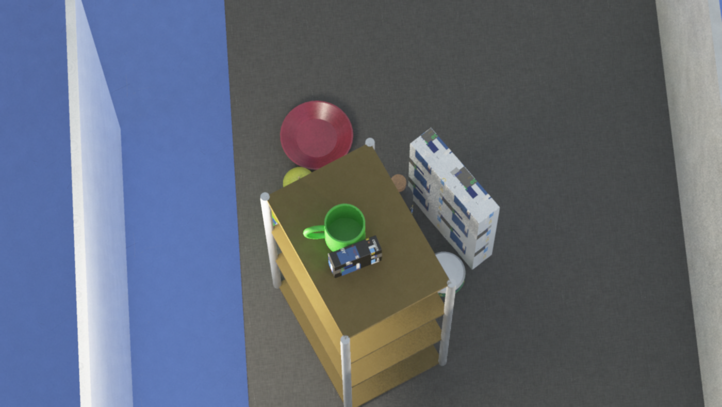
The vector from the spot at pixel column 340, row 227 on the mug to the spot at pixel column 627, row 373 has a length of 0.81 meters.
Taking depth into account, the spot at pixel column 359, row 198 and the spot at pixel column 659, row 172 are 0.86 meters apart.
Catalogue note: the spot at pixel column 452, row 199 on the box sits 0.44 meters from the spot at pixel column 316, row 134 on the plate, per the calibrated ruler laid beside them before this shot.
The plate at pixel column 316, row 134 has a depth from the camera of 4.73 meters.
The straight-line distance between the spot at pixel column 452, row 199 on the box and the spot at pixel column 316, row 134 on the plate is 0.44 meters.
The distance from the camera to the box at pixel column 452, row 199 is 4.4 meters.
